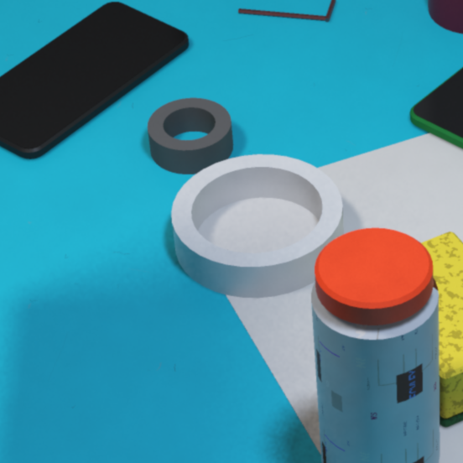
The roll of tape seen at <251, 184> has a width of 0.1 m.
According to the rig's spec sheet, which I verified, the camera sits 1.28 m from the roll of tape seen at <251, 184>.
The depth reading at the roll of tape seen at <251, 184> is 1.28 m.
